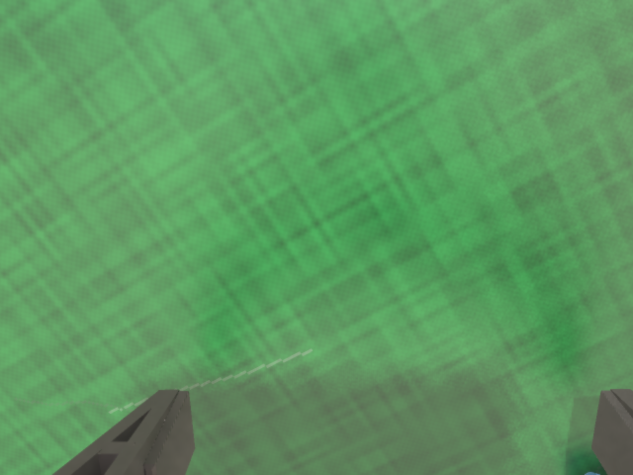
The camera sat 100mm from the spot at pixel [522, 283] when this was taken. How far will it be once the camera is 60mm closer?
40mm
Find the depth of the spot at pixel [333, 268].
102mm
